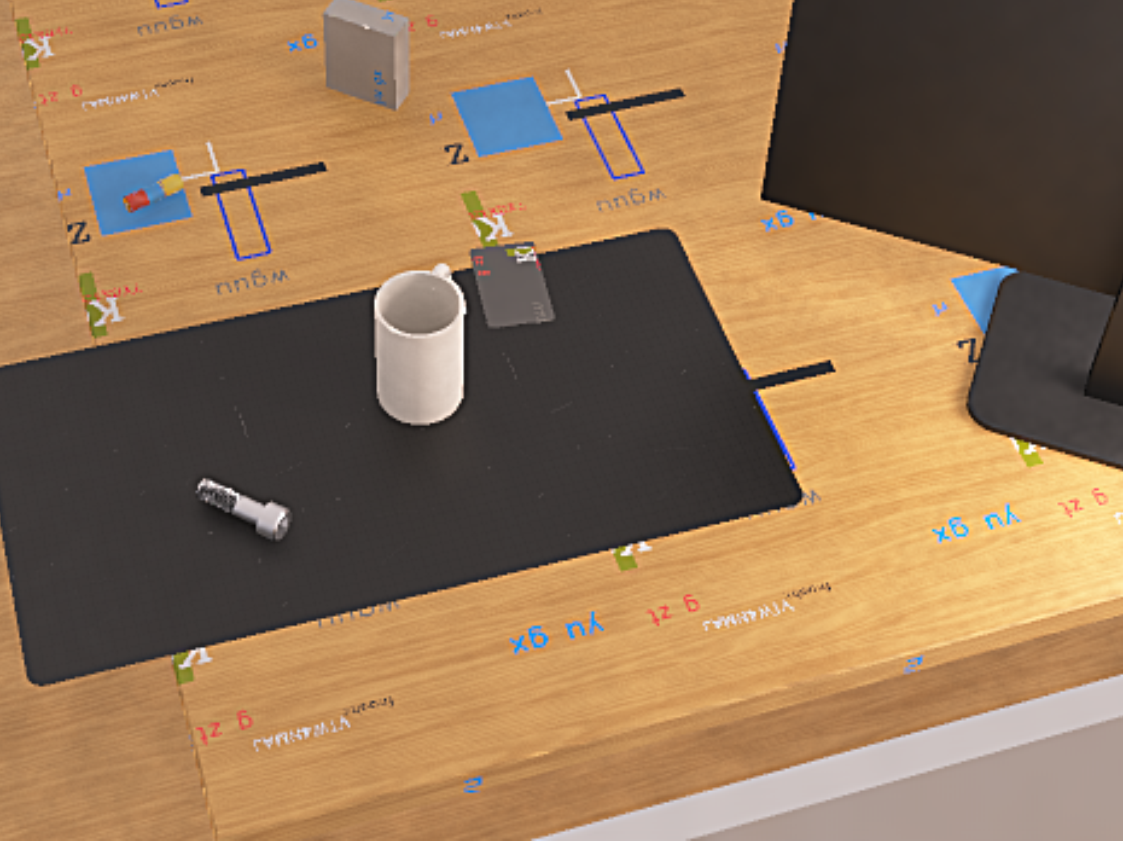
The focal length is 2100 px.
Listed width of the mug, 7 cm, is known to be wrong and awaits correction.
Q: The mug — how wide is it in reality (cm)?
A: 6 cm
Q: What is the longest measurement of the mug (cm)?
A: 12 cm
